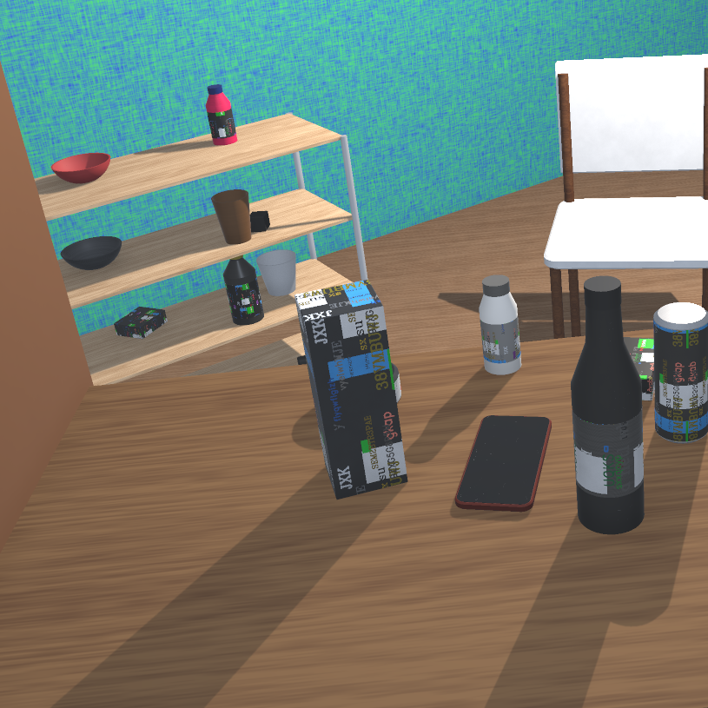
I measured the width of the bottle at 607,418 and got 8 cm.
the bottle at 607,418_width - 8 cm
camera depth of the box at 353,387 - 135 cm
